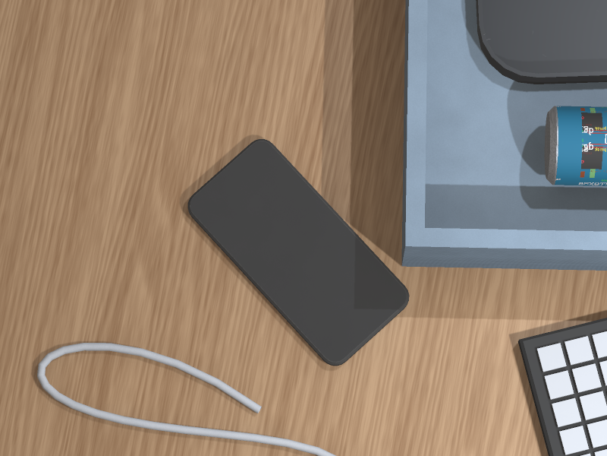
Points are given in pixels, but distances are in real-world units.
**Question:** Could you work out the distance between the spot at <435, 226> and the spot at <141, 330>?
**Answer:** 0.21 meters.

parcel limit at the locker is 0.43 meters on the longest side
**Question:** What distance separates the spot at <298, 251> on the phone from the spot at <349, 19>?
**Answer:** 0.17 meters.

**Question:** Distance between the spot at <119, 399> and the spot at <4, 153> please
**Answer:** 0.19 meters.

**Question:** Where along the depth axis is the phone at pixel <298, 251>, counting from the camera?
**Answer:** 1.79 meters.

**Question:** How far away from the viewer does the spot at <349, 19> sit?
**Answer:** 1.83 meters.

